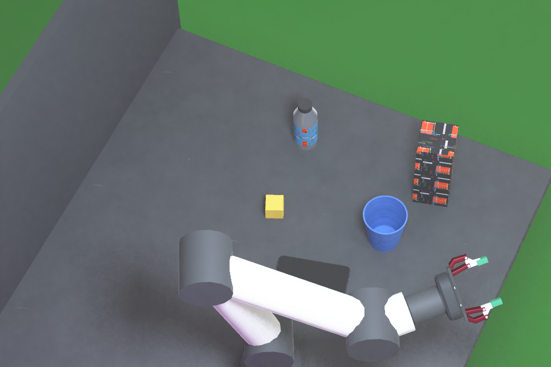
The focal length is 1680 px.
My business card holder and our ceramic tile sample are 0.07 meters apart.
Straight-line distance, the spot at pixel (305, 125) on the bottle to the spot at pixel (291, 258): 0.28 meters.
